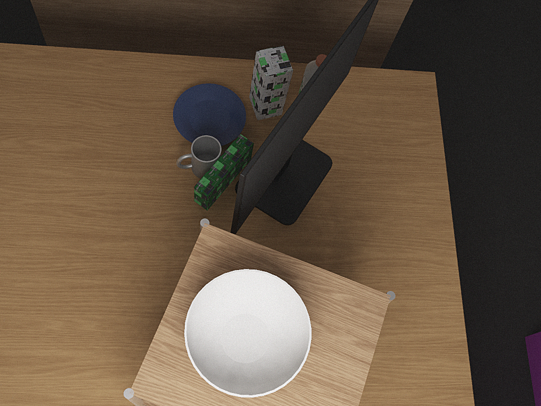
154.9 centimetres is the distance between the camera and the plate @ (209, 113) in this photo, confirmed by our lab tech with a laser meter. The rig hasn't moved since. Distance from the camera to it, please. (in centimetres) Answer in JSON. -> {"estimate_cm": 154.9}
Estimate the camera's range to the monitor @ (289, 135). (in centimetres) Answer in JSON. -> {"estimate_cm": 117.8}
